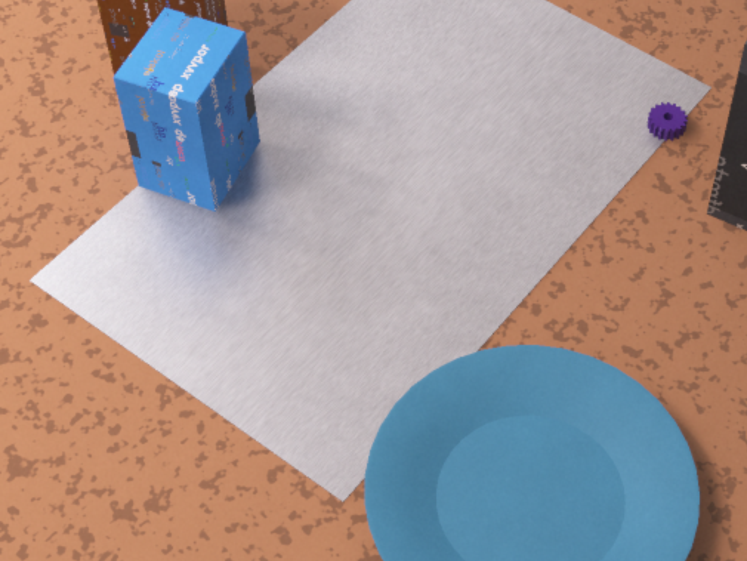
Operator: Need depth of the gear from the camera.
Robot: About 1.204 m.
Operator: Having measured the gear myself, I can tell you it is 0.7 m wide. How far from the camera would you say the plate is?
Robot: About 1.026 m.
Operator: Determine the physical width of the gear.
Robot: I think there's been a mix-up: it looks like 0.03 m, not 0.7 m.
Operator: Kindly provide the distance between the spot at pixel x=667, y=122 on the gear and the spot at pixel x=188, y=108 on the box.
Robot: About 0.372 m.
